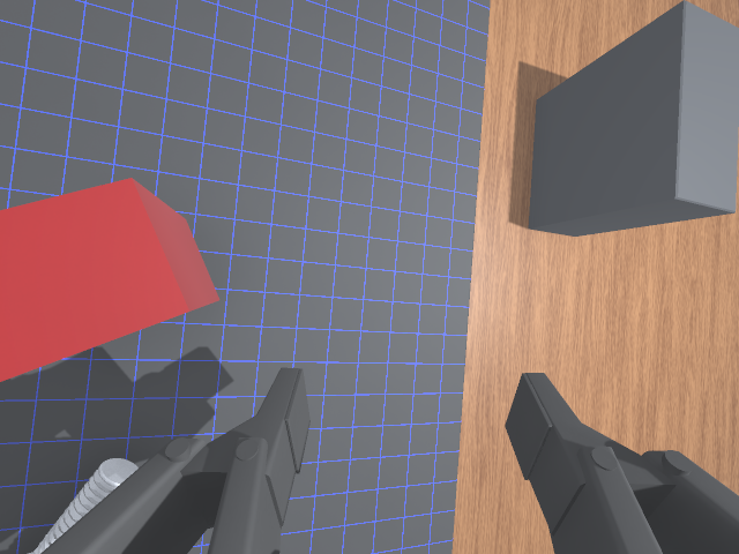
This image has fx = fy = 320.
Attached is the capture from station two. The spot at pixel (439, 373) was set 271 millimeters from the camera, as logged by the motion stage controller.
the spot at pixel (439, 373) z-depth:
271 millimeters
